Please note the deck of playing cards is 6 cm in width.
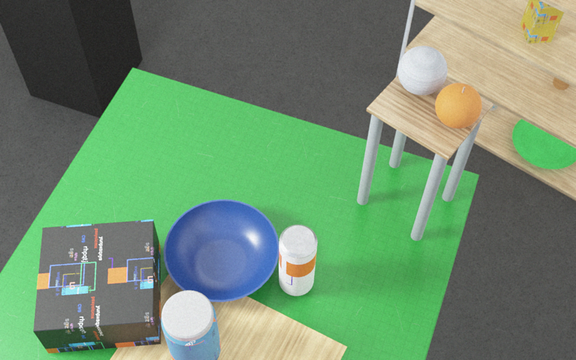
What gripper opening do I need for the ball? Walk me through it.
Distance from the camera ≈ 103.6 cm
Opposite edges: (398, 70), (447, 70)
Size in pixels = 447 - 398 = 49 px
Focal length ≈ 770 px
True size = distance from the camera × size in pixels / focal length = 103.6 × 49 / 770 = 6.6 cm
